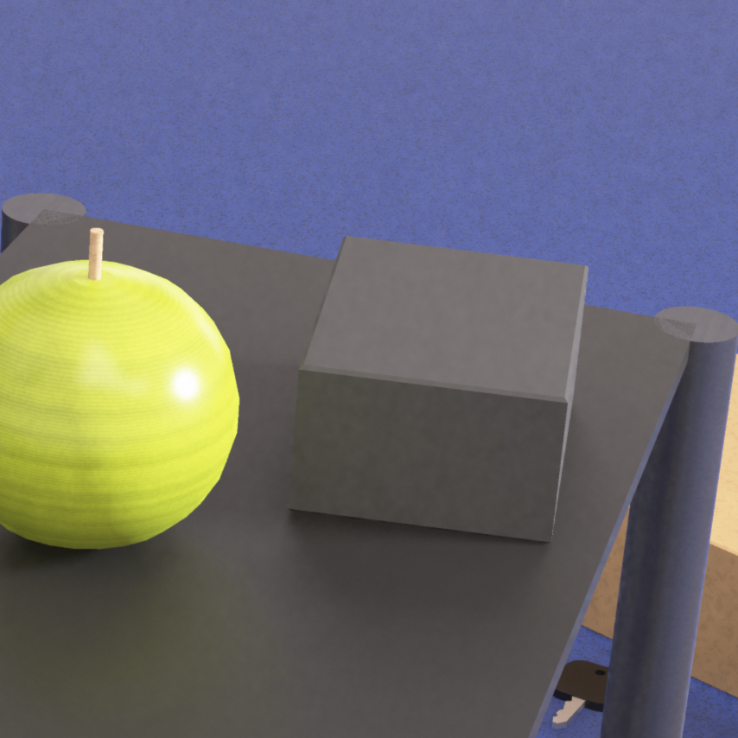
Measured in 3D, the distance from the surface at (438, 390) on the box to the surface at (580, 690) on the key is 54.1 cm.
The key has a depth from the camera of 118.4 cm.
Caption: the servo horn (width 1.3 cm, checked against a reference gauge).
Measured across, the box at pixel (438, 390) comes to 5.6 cm.
